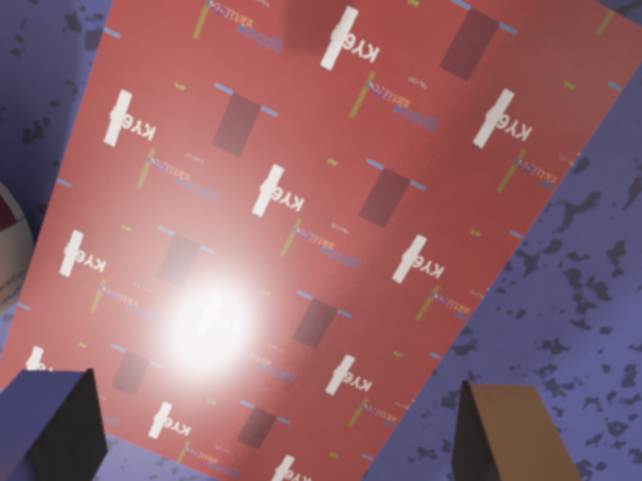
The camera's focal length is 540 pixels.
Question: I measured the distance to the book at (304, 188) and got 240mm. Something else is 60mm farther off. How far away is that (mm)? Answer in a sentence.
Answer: That would be 300mm.

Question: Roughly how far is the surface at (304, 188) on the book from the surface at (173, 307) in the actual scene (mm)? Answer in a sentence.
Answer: It comes to 91mm.

